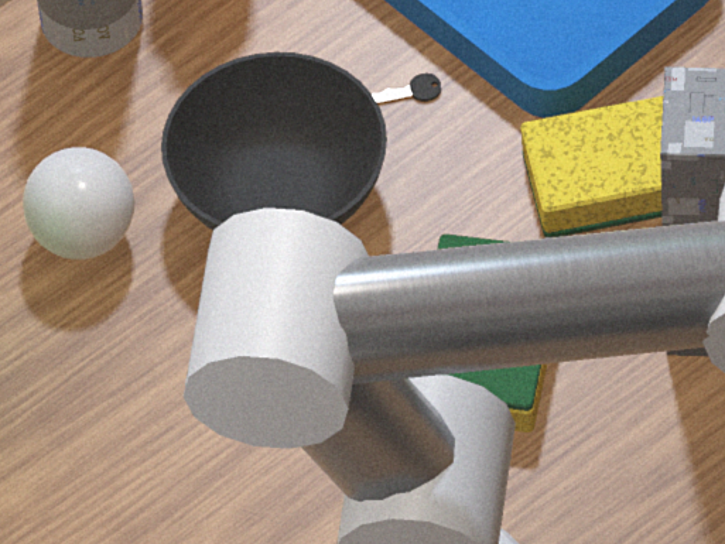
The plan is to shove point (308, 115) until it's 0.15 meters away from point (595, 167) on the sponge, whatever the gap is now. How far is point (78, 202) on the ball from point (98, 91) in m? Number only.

0.14

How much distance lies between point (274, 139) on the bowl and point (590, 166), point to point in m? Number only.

0.2

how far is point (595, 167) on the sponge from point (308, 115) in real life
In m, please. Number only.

0.18

